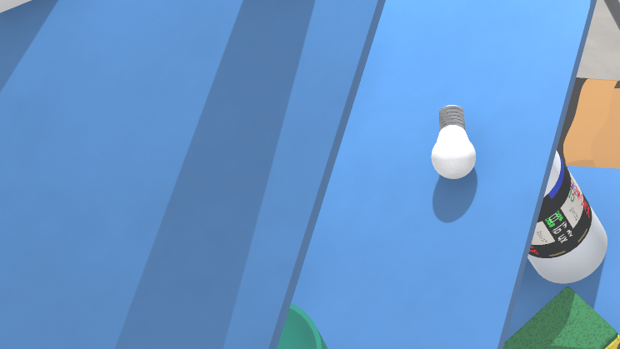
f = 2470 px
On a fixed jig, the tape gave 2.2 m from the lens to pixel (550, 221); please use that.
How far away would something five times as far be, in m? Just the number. 11
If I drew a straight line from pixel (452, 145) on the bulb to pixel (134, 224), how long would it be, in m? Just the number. 0.38
